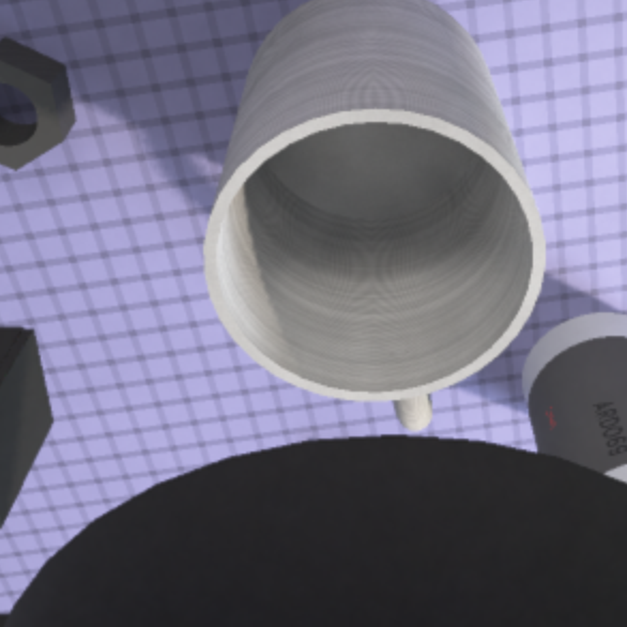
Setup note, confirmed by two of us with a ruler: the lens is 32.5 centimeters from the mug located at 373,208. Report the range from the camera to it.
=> 32.5 centimeters.
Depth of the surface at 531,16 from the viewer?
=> Approximately 28.9 centimeters.
